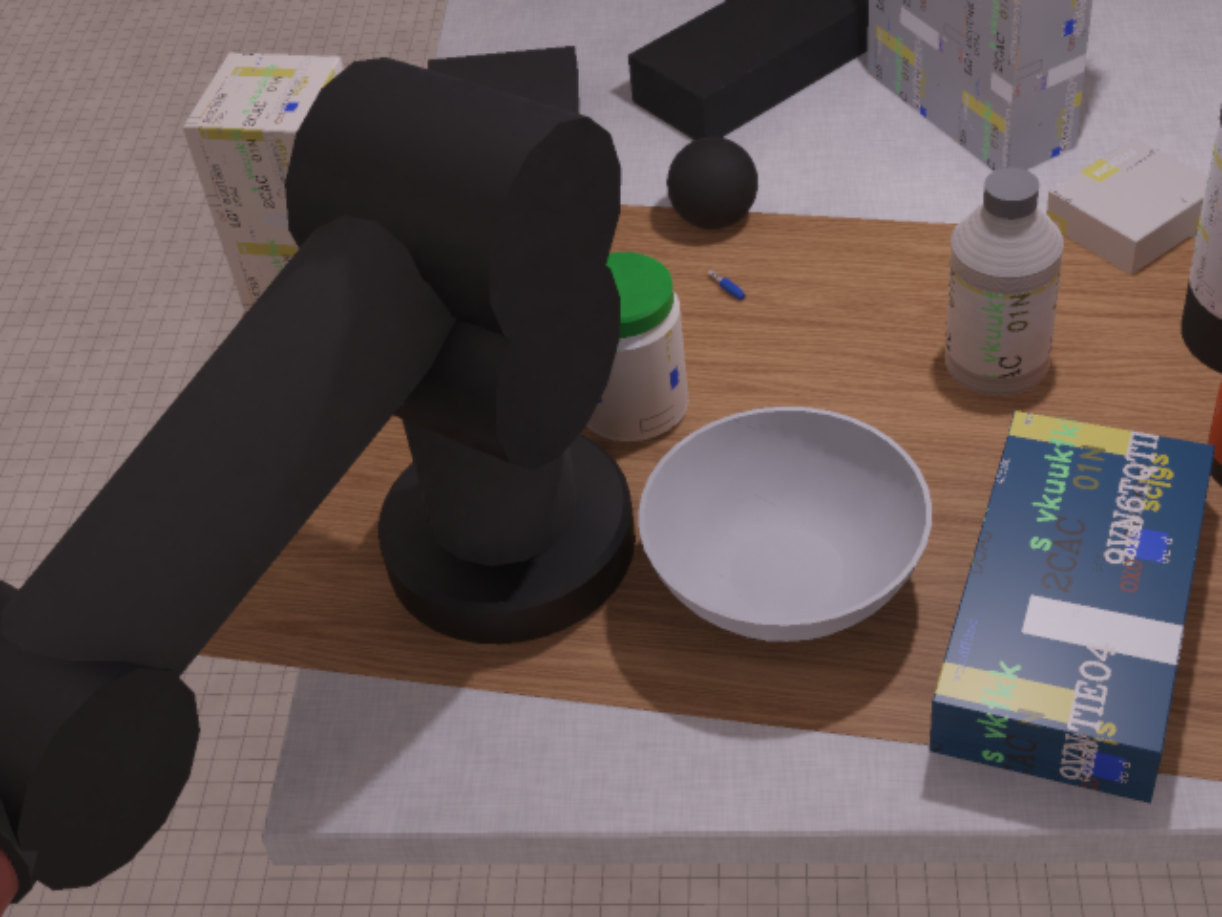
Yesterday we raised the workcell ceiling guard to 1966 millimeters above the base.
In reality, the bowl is 154 millimeters wide.
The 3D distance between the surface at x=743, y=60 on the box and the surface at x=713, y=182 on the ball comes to 152 millimeters.
